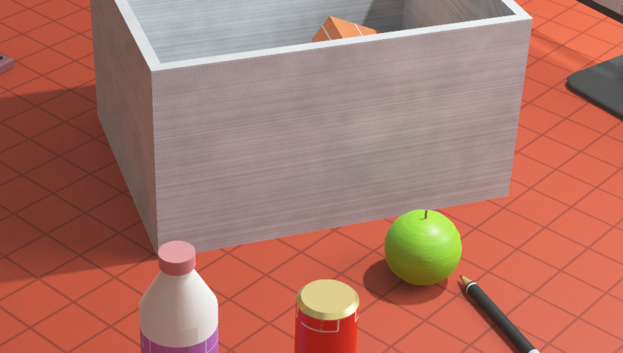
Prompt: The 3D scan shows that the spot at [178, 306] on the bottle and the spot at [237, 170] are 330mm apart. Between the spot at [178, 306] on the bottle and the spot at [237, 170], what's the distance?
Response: Using the given value, 330mm.

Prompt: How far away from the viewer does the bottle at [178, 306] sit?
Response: 1229mm from the camera.

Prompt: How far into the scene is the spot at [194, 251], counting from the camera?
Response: The camera is 1228mm from the spot at [194, 251].

